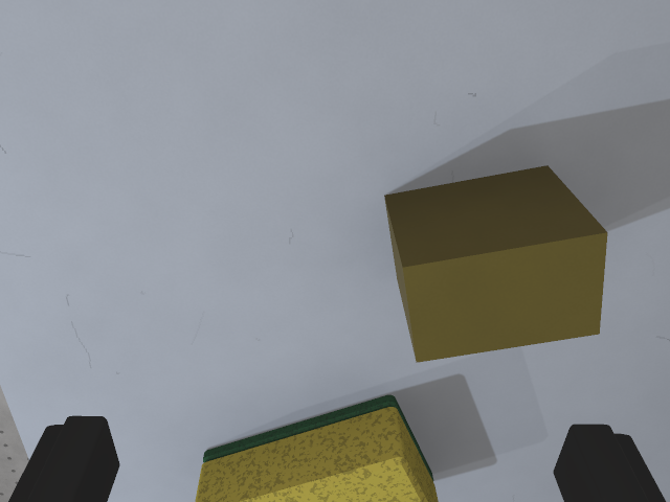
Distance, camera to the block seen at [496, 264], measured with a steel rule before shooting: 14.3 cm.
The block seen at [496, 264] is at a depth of 14.3 cm.
